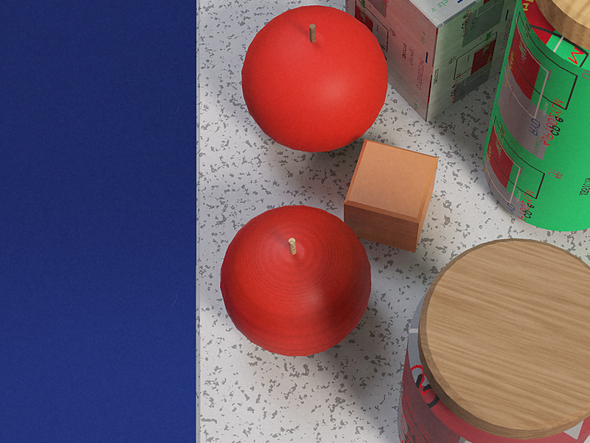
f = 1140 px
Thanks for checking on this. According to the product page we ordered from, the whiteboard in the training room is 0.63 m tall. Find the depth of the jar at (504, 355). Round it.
about 0.36 m

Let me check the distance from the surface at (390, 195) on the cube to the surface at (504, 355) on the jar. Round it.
about 0.13 m

